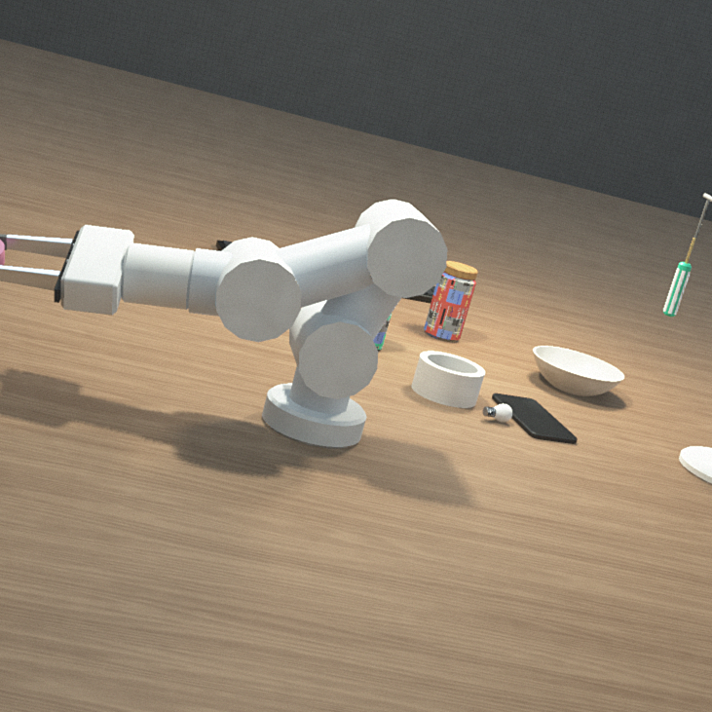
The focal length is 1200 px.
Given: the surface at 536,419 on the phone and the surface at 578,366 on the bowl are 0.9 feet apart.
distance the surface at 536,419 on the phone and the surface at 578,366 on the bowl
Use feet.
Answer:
0.9 feet
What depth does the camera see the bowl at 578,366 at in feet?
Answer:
roughly 5.6 feet
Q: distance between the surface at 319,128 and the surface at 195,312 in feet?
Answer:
roughly 9.5 feet
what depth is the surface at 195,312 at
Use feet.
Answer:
roughly 3.8 feet
